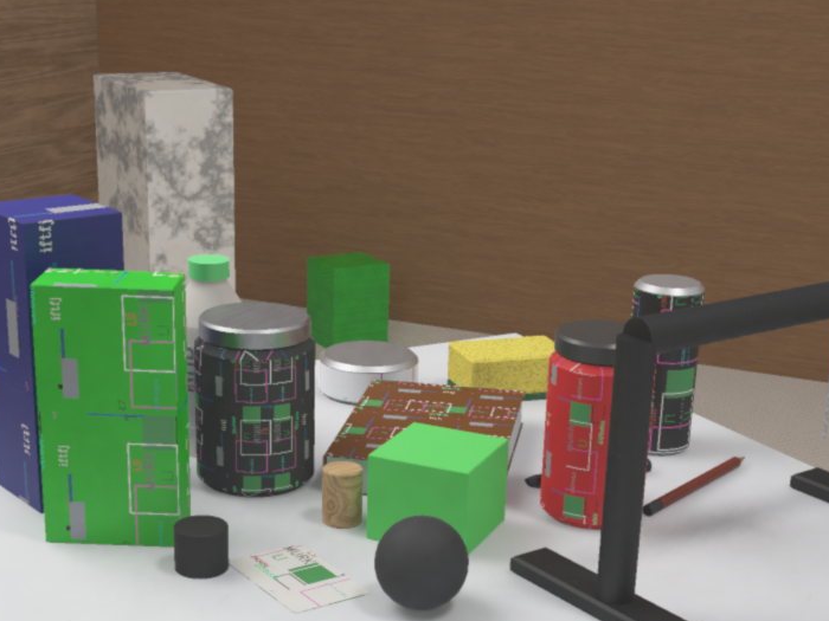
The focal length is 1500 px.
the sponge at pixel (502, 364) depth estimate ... 49.8 inches
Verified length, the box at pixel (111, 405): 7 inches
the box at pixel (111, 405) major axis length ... 7 inches
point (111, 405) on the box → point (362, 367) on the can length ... 13.3 inches
